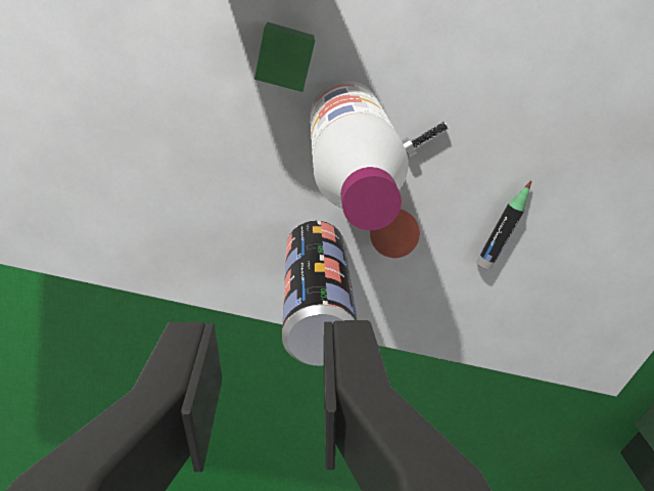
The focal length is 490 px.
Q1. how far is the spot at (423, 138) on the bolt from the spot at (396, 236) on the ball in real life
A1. 8.2 cm

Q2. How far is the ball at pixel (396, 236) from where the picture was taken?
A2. 40.2 cm

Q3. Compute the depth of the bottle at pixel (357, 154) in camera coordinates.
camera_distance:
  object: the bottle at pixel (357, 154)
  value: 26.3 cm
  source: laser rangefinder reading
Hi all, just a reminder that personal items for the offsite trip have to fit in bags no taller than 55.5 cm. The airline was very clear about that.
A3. 26.3 cm

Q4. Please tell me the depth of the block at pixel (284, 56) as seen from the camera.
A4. 33.7 cm

